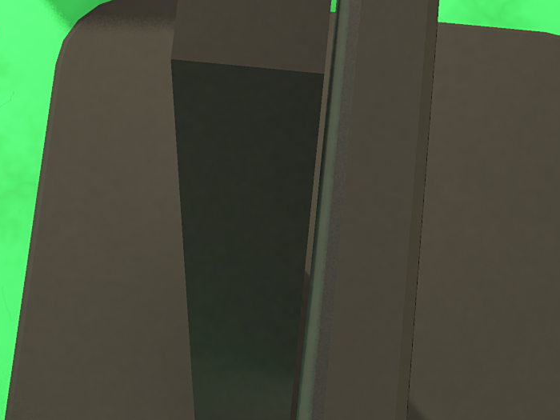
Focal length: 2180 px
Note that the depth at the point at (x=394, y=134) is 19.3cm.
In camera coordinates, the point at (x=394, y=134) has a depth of 19.3cm.
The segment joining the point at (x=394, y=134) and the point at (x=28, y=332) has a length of 43.6cm.
